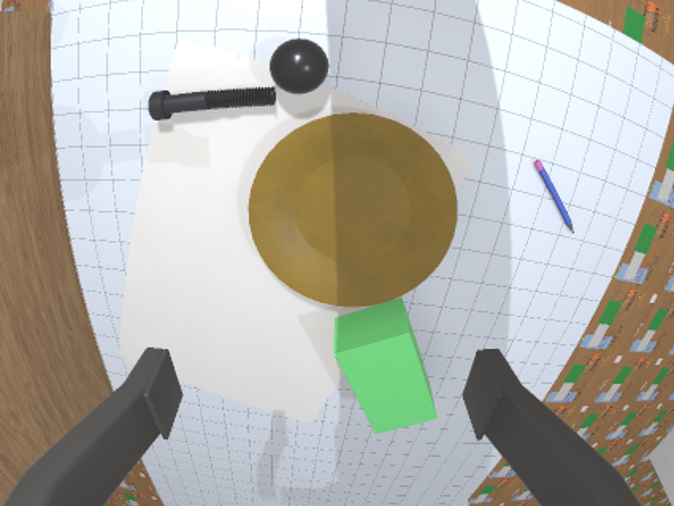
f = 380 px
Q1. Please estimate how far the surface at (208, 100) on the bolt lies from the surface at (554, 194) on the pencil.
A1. approximately 30.6 centimetres

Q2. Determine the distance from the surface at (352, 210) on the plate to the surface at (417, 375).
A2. approximately 16.6 centimetres

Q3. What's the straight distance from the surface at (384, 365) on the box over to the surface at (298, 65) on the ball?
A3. approximately 26.1 centimetres

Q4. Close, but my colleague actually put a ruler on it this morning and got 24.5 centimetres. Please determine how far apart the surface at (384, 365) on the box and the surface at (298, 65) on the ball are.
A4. 24.5 centimetres

